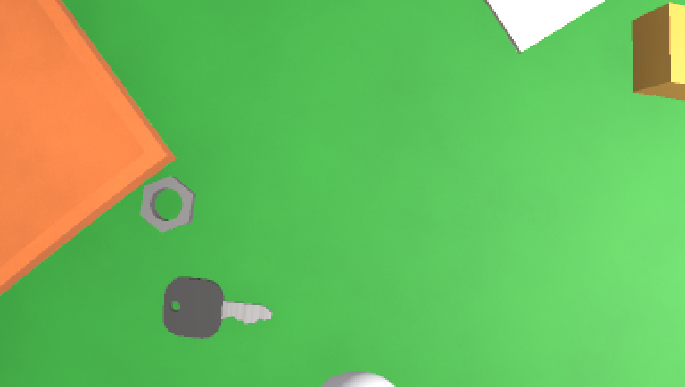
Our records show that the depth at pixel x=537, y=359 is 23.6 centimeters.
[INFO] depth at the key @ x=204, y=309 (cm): 22.4
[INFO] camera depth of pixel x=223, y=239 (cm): 22.7
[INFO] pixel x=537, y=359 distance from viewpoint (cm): 23.6
